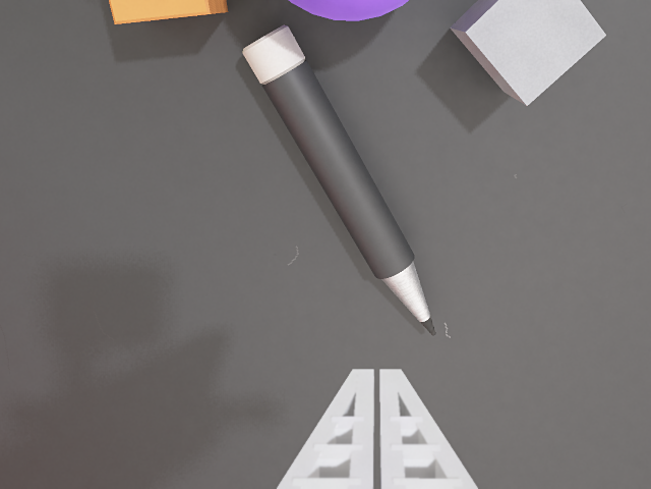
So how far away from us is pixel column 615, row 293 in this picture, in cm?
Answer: 25.4 cm
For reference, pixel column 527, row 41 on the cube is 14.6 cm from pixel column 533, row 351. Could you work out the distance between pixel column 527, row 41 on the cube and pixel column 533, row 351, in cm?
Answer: 14.6 cm
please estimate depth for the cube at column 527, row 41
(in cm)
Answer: 18.5 cm
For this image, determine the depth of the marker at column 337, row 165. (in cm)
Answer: 21.8 cm
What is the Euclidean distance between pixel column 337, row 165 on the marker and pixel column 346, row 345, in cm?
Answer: 9.3 cm
